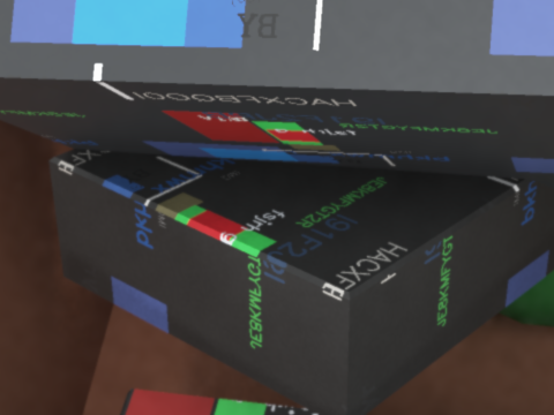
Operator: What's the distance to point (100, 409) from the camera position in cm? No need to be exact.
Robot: 30 cm
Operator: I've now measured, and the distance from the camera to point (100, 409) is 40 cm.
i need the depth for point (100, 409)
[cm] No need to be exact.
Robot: 40 cm
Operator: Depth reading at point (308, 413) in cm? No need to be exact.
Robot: 31 cm
